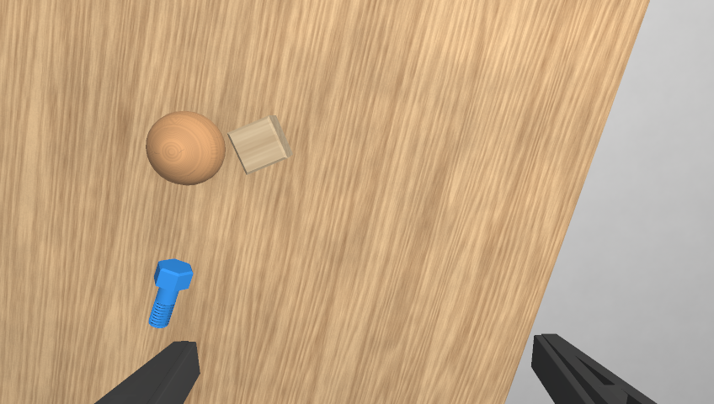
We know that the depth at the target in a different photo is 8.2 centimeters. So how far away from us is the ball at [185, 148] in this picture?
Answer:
20.7 centimeters
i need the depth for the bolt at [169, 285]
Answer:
24.3 centimeters
